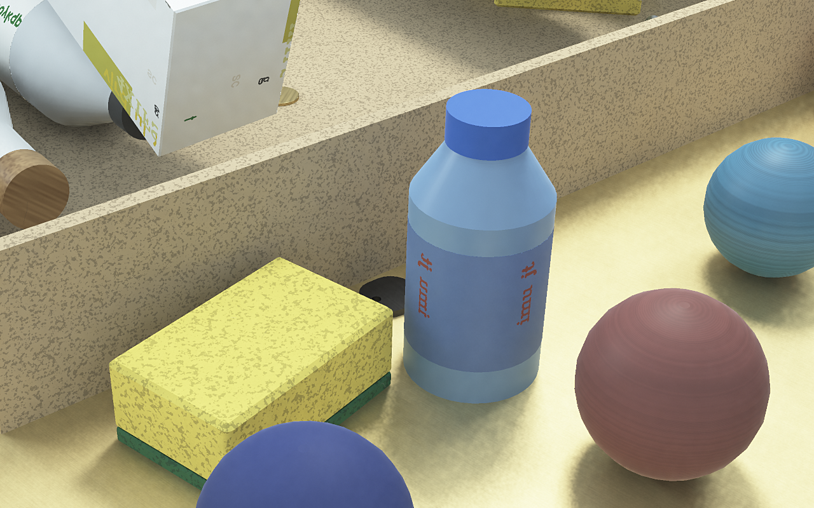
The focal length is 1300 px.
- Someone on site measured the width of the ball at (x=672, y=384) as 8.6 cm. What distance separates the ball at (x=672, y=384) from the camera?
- That's 56.1 cm.
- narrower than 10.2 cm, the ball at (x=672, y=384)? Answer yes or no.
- yes
